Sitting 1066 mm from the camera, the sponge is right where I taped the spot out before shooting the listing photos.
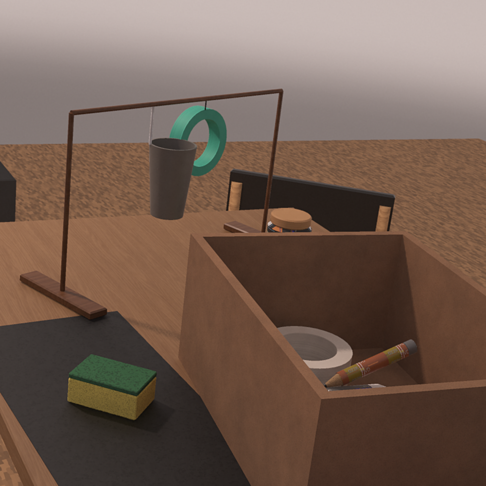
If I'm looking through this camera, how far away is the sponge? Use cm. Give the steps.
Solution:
Distance ~ 106.6 cm, as given
There's nothing to calculate: the depth is 106.6 cm.
